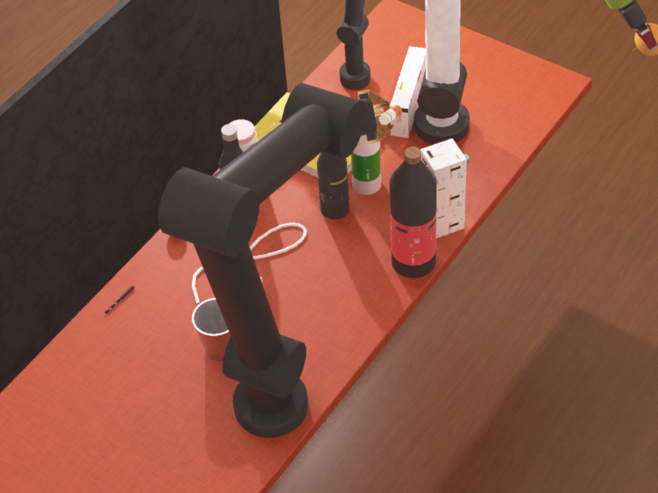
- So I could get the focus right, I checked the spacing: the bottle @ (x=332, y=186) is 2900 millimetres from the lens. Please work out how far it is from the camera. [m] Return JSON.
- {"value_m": 2.9}
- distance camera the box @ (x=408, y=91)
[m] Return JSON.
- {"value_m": 3.08}
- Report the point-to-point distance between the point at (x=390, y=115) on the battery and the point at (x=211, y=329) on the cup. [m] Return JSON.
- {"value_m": 0.53}
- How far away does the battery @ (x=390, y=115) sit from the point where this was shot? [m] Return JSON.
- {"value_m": 2.76}
